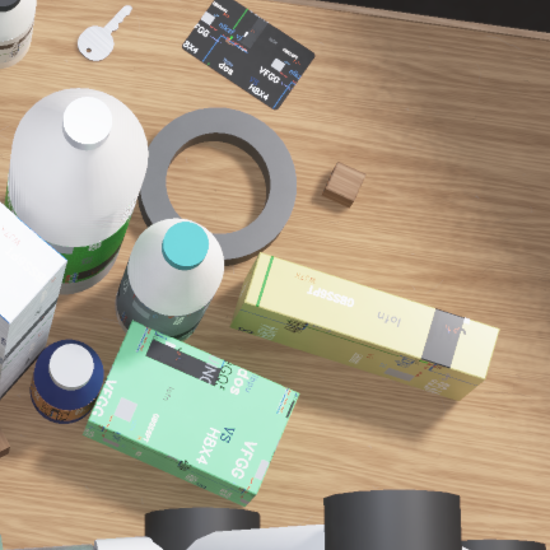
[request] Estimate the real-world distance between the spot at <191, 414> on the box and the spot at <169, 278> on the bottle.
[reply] About 0.4 ft.
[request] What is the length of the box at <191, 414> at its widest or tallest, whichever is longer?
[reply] About 0.4 ft.
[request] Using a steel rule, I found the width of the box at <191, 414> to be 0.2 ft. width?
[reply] 0.2 ft.
